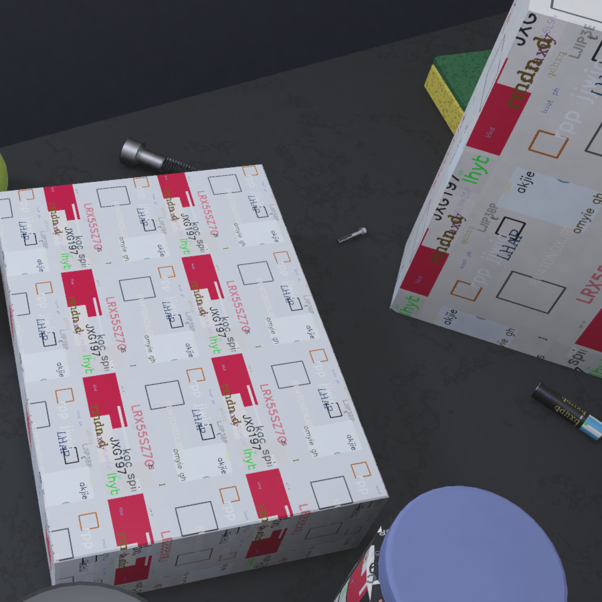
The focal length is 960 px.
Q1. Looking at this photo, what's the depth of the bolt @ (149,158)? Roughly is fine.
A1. 0.63 m

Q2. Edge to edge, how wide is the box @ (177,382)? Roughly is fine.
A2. 0.16 m

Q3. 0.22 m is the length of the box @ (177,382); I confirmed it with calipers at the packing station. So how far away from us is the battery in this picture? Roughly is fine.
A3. 0.55 m

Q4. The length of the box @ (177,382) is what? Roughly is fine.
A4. 0.22 m

